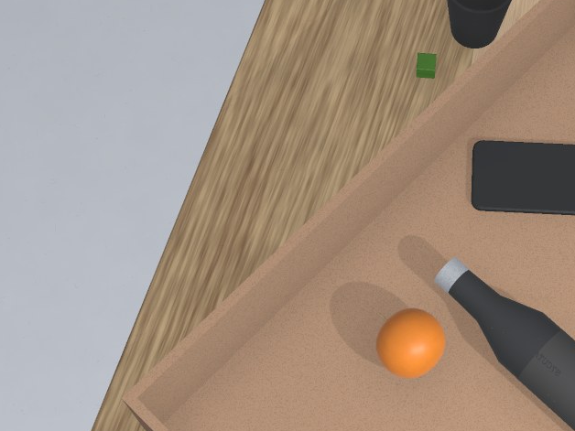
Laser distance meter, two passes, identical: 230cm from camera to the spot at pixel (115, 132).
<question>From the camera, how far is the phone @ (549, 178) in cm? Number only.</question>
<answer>135.6</answer>
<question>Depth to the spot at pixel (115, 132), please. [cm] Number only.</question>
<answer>230</answer>
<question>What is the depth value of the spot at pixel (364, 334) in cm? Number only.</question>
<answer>131.8</answer>
